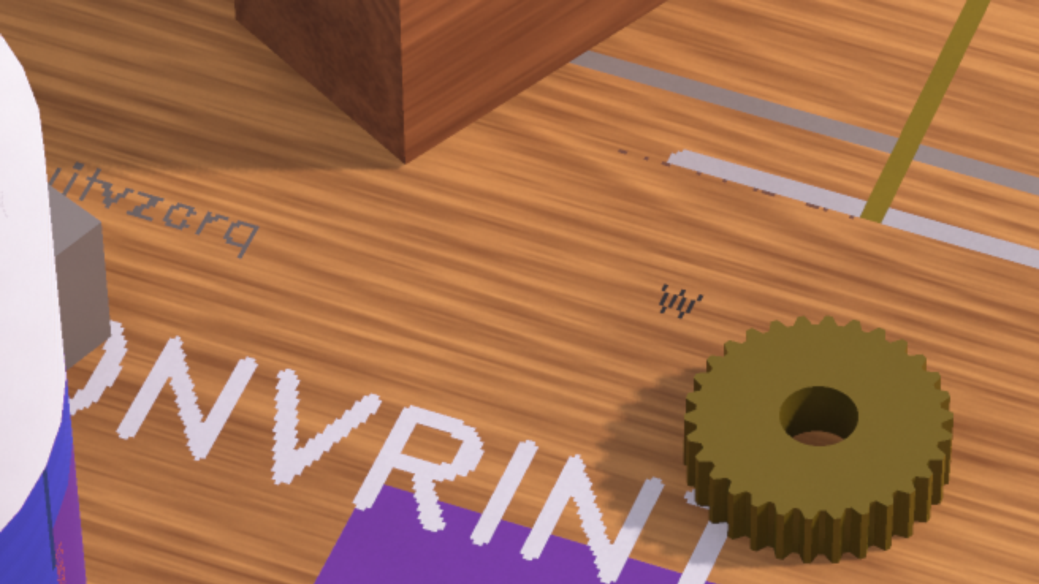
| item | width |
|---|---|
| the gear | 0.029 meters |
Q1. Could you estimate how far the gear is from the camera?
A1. 0.718 meters

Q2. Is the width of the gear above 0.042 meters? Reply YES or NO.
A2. NO

